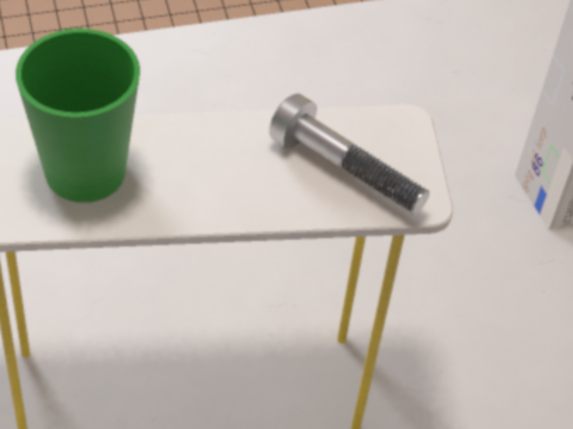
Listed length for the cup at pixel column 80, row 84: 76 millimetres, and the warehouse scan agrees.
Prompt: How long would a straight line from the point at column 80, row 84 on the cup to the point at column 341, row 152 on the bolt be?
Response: approx. 123 millimetres

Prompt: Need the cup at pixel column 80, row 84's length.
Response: 76 millimetres

